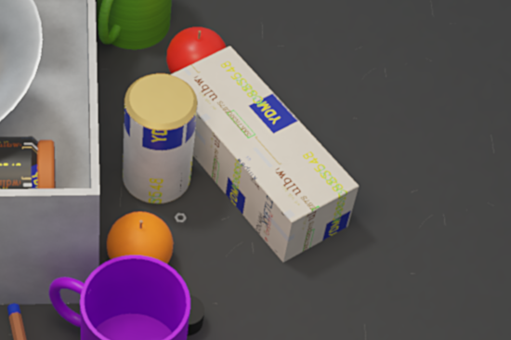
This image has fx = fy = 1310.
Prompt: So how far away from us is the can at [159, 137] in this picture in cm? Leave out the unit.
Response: 117.8

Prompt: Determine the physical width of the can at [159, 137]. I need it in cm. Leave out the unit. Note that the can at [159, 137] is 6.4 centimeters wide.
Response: 6.4

